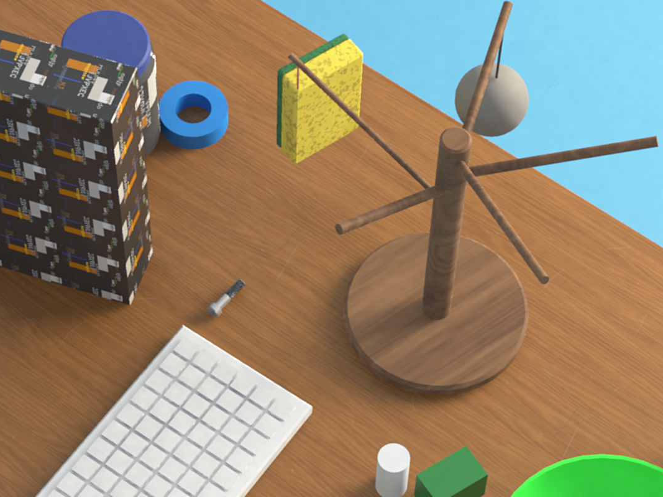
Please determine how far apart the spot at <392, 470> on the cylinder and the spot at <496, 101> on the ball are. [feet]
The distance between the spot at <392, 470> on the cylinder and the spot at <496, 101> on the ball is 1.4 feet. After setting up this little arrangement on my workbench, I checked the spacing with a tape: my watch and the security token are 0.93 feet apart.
1.4 feet
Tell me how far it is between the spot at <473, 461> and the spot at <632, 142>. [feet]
1.3 feet
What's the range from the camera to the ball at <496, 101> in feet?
8.4 feet
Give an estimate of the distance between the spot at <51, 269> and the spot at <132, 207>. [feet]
0.5 feet
